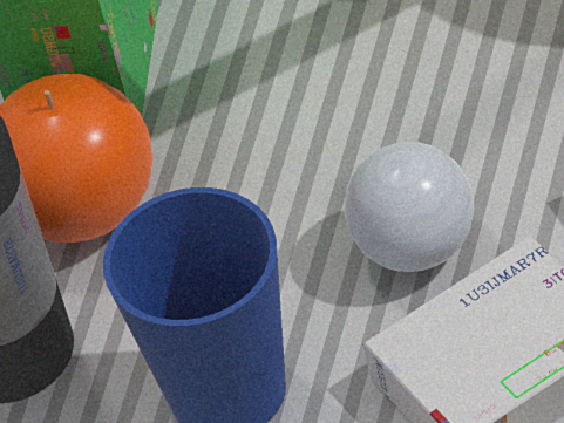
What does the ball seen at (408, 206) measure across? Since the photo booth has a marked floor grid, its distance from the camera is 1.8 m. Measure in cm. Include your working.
Distance from the camera ≈ 180.0 cm (from the question)
Endpoints: (344, 206), (473, 206)
Span in pixels = 473 − 344 = 129 px
Focal length ≈ 4080 px
Real span = distance from the camera × span in pixels / focal length = 180.0 × 129 / 4080 = 5.7 cm
